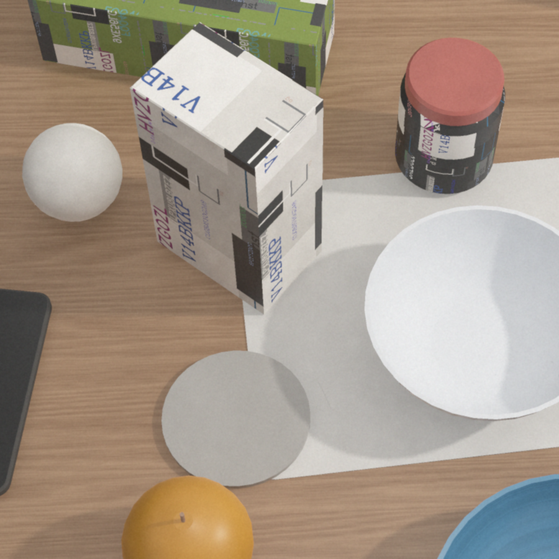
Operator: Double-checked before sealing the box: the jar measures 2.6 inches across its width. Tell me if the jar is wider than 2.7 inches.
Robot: No.
